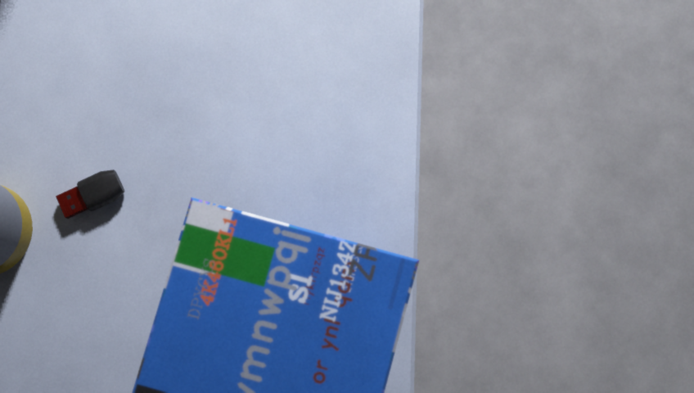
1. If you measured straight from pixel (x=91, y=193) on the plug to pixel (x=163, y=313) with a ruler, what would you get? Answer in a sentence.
Taking depth into account, pixel (x=91, y=193) on the plug and pixel (x=163, y=313) are 0.2 metres apart.
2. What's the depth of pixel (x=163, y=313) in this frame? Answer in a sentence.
The distance from the camera to pixel (x=163, y=313) is 0.27 metres.
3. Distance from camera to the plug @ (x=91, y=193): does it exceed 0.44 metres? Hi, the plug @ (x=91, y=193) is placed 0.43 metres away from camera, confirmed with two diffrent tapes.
Nope
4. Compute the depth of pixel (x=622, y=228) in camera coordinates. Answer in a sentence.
Pixel (x=622, y=228) has a depth from the camera of 1.06 metres.
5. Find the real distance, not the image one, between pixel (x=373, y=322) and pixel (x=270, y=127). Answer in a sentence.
Measured in 3D, the distance from pixel (x=373, y=322) to pixel (x=270, y=127) is 0.2 metres.
